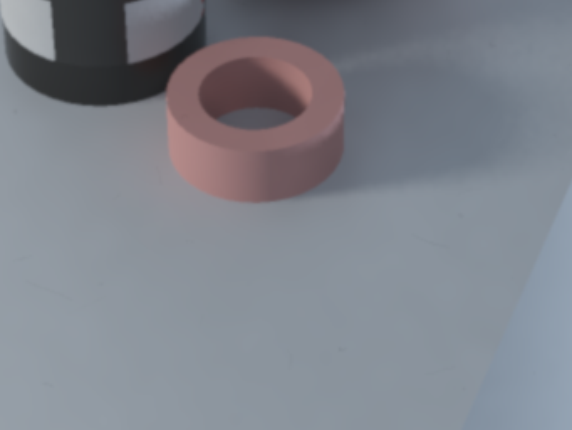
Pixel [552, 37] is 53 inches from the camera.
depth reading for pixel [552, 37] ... 53 inches.
